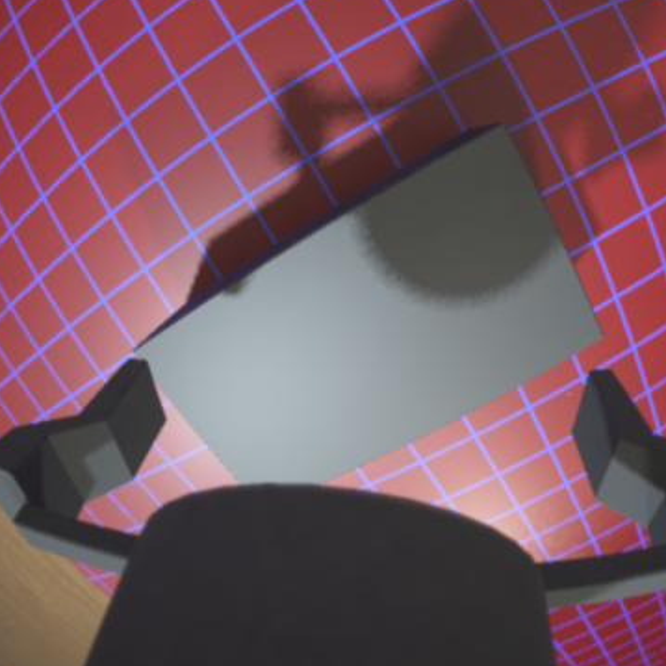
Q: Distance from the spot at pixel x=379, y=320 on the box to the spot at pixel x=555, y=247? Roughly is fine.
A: 6 cm.
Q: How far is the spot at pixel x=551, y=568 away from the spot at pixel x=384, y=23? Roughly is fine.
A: 19 cm.
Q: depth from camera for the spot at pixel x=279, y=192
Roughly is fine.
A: 19 cm.
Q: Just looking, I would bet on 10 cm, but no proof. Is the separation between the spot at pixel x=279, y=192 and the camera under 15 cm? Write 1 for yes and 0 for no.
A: 0
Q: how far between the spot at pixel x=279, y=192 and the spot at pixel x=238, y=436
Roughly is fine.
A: 10 cm.
